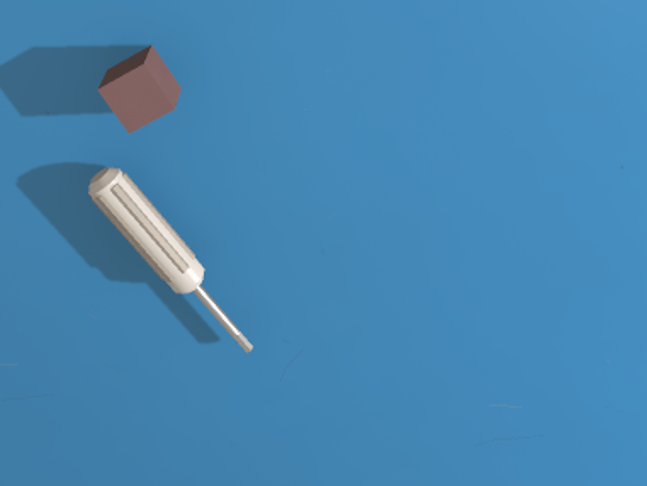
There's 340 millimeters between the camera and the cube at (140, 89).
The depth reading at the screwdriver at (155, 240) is 377 millimeters.
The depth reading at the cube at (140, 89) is 340 millimeters.
